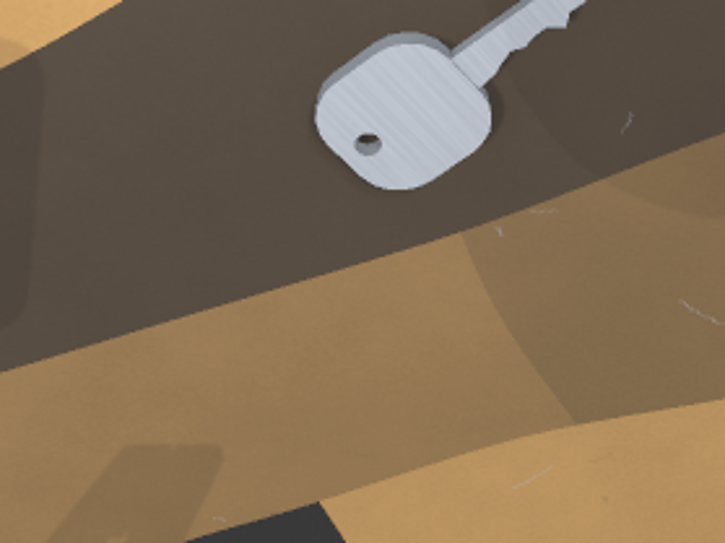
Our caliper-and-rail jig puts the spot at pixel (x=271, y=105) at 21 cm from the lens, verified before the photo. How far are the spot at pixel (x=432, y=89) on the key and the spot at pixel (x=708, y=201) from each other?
I get 4.9 cm.

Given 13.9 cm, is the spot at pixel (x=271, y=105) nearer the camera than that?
no

